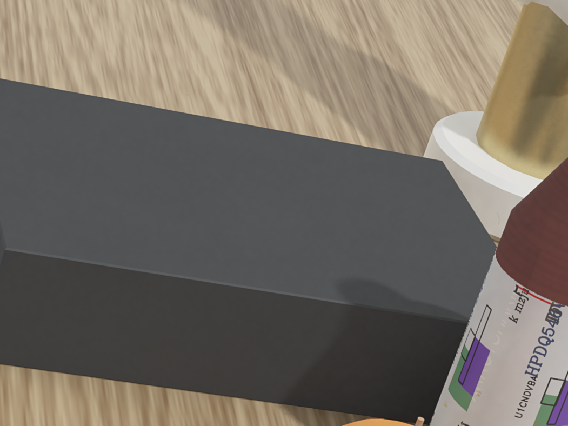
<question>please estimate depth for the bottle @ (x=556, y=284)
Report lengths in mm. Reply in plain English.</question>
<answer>The depth is 918 millimetres.</answer>
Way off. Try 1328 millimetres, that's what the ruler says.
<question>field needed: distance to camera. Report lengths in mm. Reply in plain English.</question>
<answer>It's 1328 millimetres away.</answer>
